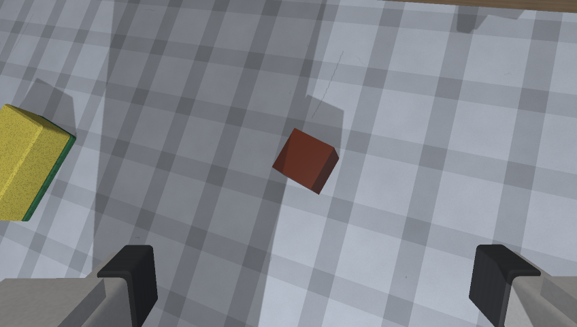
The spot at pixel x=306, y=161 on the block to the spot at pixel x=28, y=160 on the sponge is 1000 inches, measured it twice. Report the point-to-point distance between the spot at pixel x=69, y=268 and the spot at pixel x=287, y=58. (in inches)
approx 11.1 inches
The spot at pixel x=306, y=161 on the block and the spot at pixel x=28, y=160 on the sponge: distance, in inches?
I think there's been a mix-up: it looks like 10.5 inches, not 1000 inches.
